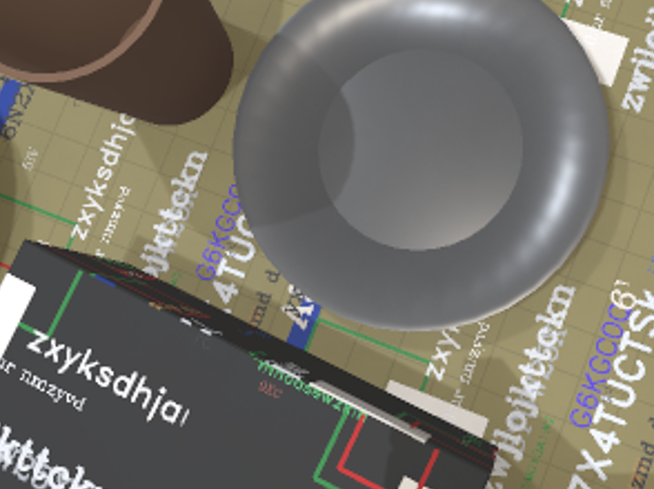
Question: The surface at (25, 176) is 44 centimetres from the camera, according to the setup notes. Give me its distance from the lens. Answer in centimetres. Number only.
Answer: 44

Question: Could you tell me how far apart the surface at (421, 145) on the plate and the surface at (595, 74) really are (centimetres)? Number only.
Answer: 8.3

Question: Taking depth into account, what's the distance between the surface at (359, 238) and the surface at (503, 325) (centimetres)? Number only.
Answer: 7.6

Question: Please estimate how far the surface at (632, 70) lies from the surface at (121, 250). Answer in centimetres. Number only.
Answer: 25.4

